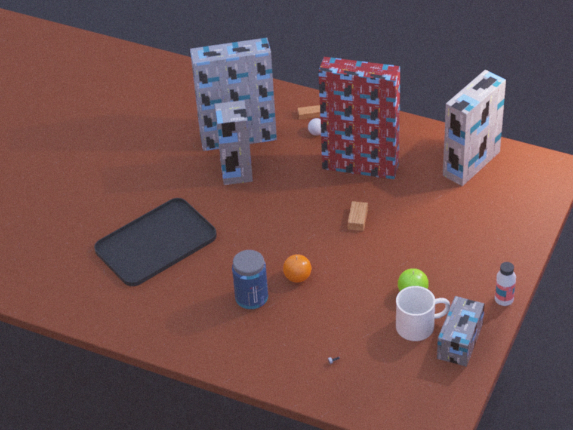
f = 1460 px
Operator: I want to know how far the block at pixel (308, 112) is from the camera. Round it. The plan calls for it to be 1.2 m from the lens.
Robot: 3.7 m
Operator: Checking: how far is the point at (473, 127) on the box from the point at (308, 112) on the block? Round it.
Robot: 0.5 m
